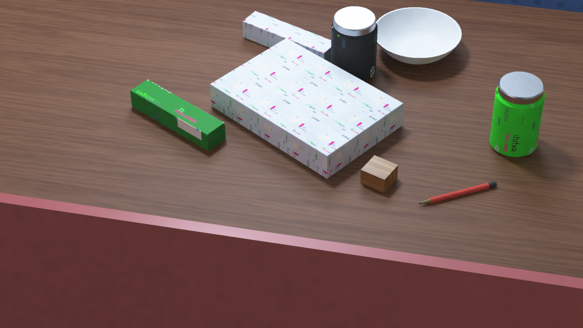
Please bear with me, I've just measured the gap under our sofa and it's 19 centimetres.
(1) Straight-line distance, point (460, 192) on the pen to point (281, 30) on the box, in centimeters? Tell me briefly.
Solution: It's about 52 centimetres.
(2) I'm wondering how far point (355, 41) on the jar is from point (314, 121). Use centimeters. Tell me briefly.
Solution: Close to 19 centimetres.
